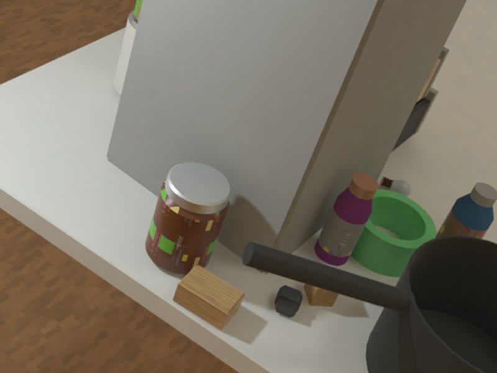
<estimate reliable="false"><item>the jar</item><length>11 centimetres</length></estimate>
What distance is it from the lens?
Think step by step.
True size ≈ 11.8 cm
Edges: (170, 271), (205, 164)
Size in the image = sqrt((205 - 170)^2 + (271 - 164)^2) = 113 px
Focal length ≈ 840 px
Distance from the camera = focal length * true size / size in the image = 840 * 11.8 / 113 = 87.7 cm
